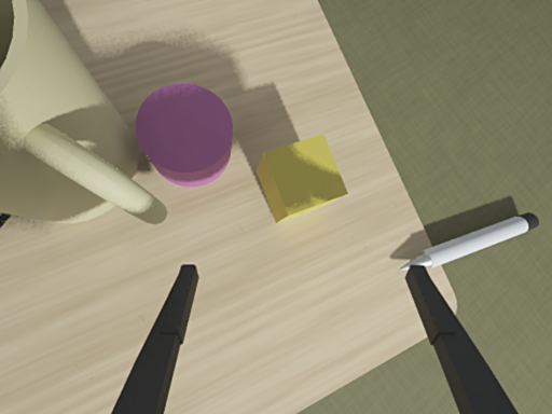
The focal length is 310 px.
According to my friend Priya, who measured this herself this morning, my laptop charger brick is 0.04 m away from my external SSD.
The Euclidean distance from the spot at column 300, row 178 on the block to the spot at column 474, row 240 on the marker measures 0.127 m.
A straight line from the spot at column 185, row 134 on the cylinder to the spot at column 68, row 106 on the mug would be 0.06 m long.
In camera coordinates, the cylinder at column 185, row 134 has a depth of 0.153 m.
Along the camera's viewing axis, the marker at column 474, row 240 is 0.197 m out.
